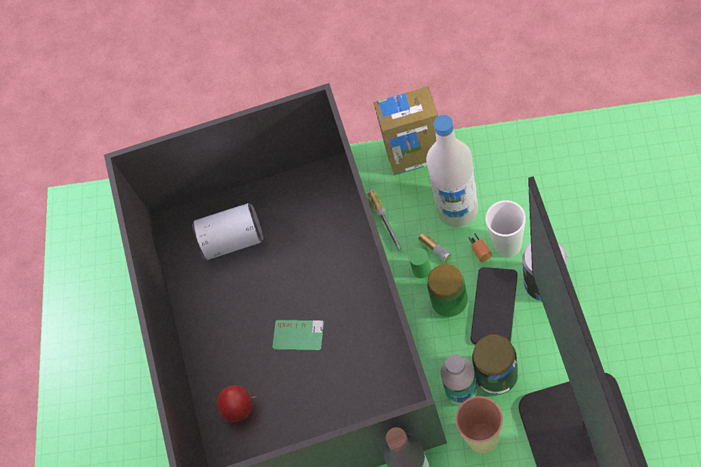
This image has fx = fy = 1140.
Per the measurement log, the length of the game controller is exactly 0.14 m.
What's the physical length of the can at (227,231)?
Approximately 0.12 m

